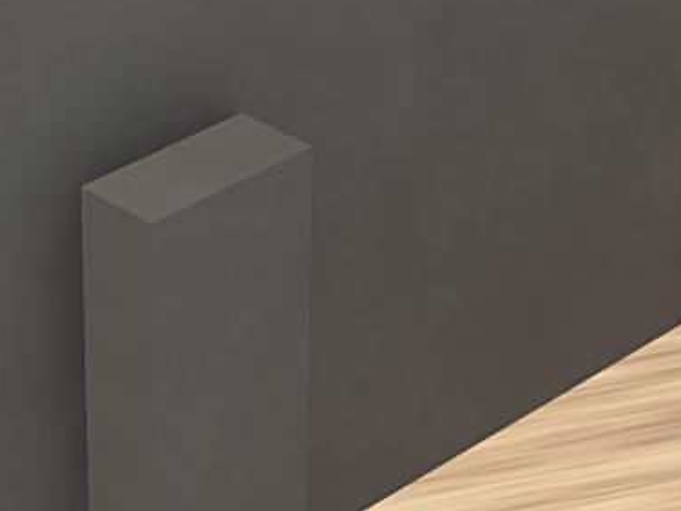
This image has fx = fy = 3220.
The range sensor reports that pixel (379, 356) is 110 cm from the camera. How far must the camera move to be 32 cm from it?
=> That would be 78 cm.
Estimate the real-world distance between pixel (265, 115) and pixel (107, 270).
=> I get 8.2 cm.
